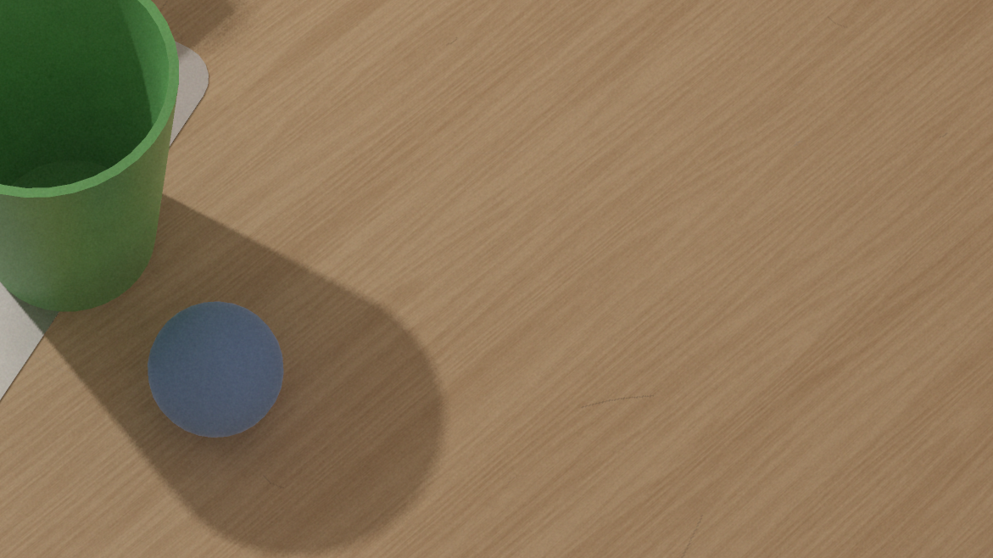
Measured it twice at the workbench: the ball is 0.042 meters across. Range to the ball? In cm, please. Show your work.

Actual size = 4.2 cm (from the question)
Endpoints: (167, 417), (263, 321)
Size in pixels = √((263 − 167)² + (417 − 321)²) = 136 px
Focal length ≈ 2490 px
Distance = focal length × actual size / size in pixels = 2490 × 4.2 / 136 = 76.9 cm
